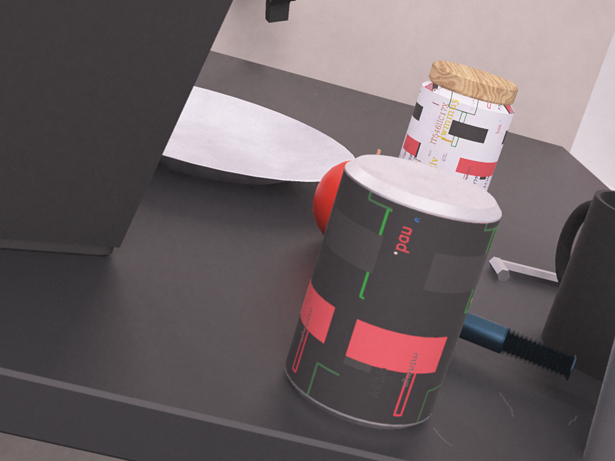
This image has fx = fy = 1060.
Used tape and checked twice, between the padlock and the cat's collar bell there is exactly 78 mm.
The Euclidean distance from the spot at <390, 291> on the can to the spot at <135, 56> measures 163 mm.
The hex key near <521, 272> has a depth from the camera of 764 mm.
